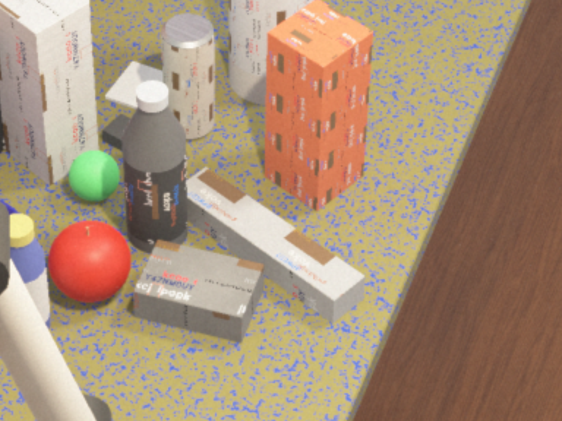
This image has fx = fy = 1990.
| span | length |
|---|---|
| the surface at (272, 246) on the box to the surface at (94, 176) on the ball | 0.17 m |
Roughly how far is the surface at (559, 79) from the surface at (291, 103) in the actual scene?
1.39 m

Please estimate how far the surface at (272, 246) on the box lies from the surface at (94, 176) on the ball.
0.17 m

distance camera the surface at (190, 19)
1.73 m

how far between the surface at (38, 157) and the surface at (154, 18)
0.24 m

